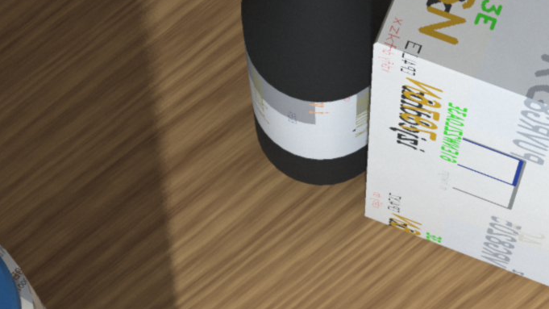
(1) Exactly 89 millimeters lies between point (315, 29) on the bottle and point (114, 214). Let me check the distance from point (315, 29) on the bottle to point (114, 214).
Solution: 89 millimeters
